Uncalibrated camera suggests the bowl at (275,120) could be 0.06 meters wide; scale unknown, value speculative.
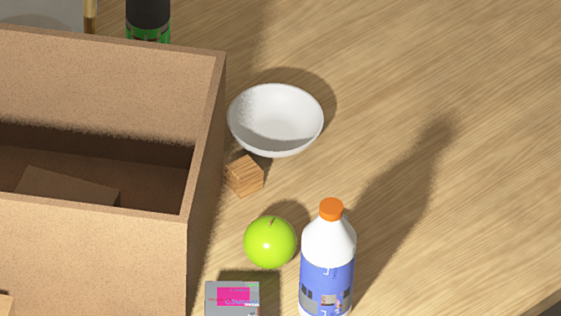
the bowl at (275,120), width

0.13 meters

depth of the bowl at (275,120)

4.44 meters

